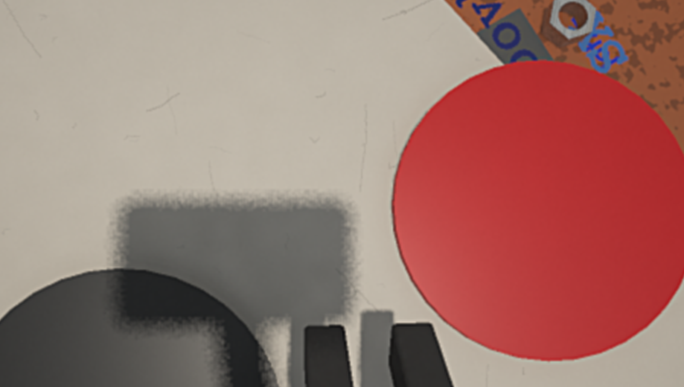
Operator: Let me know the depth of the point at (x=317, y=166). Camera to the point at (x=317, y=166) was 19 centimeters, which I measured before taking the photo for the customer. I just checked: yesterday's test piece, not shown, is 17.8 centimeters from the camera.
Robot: Depth: 19 centimeters.
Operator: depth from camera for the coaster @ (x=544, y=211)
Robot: 19.2 centimeters from the camera.
